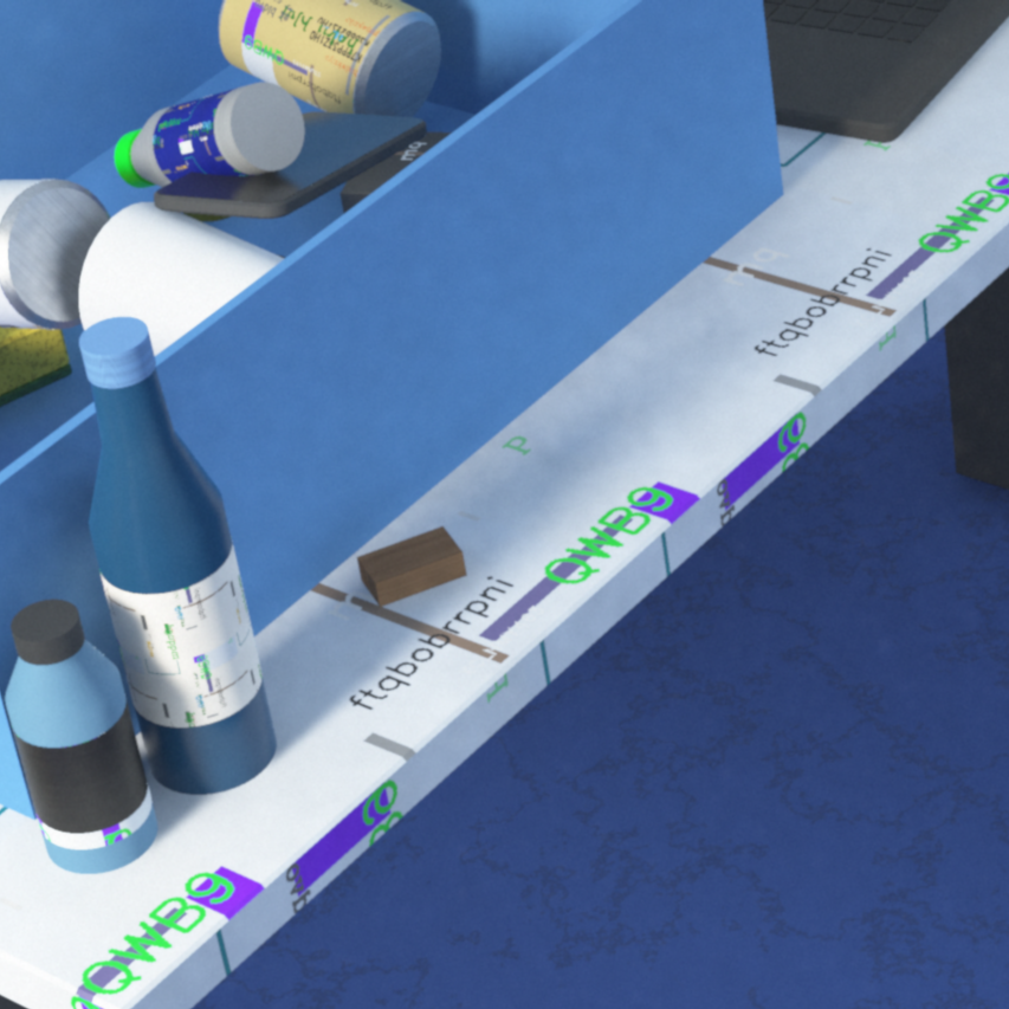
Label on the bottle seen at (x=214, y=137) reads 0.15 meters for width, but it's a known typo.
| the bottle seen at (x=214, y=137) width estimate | 0.04 meters. |
